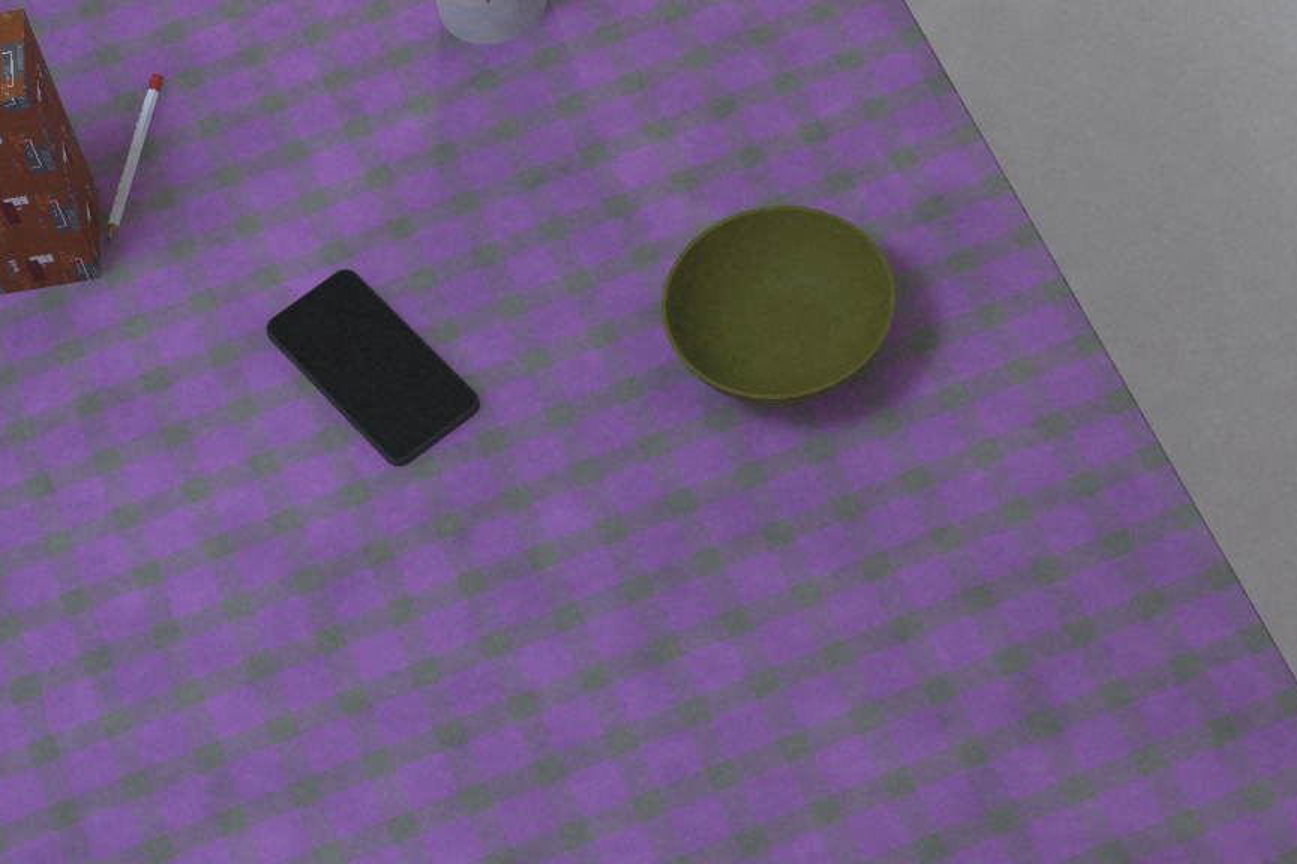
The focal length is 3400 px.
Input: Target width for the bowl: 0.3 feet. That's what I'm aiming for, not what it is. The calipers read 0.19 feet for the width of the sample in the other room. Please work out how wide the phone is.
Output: about 0.2 feet
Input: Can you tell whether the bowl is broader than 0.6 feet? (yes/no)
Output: no
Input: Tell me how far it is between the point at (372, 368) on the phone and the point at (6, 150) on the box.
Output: about 0.9 feet
